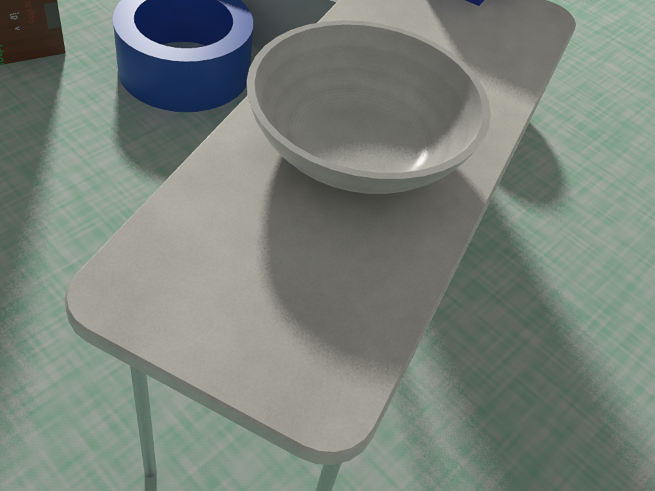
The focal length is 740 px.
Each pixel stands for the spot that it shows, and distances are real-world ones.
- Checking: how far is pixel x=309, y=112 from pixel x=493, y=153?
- 7.9 centimeters
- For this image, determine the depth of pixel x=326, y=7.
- 58.1 centimeters
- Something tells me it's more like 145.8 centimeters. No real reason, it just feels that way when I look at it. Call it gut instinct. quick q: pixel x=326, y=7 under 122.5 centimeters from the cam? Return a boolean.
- true
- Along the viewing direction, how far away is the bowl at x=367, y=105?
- 31.6 centimeters
